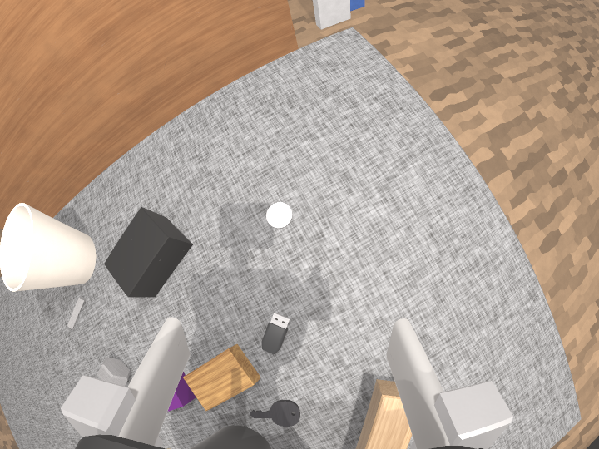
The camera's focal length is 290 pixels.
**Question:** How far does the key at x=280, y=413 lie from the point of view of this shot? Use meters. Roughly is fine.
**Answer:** 0.21 meters

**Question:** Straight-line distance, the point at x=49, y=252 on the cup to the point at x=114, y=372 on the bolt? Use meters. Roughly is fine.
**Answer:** 0.13 meters

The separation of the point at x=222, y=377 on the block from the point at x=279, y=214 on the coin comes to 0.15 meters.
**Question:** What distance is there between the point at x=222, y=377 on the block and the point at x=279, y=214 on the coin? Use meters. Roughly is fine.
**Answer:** 0.15 meters

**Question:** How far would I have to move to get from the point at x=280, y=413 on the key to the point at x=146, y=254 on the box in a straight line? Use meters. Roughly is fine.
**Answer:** 0.18 meters

